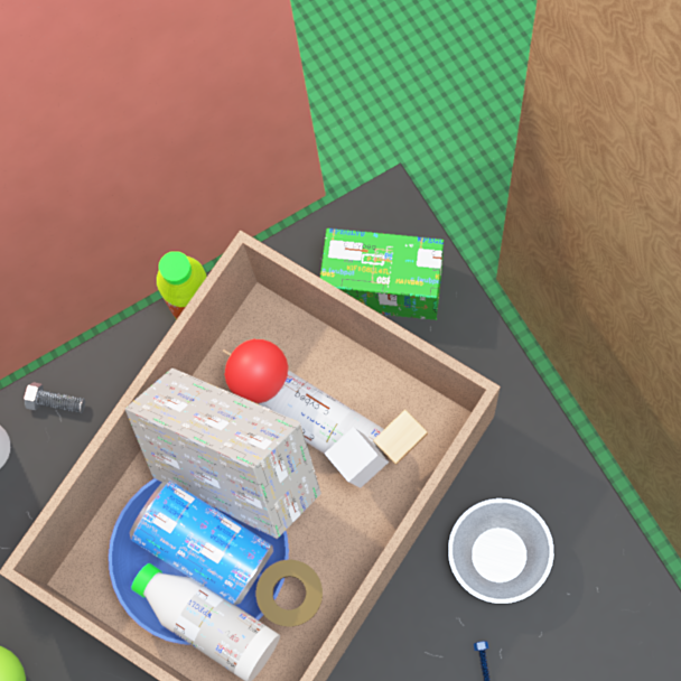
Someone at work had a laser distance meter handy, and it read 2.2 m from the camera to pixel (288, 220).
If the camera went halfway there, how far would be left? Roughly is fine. 1.1 m
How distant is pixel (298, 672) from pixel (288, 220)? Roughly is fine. 1 m
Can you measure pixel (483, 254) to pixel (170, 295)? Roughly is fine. 0.9 m
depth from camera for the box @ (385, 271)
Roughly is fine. 1.4 m
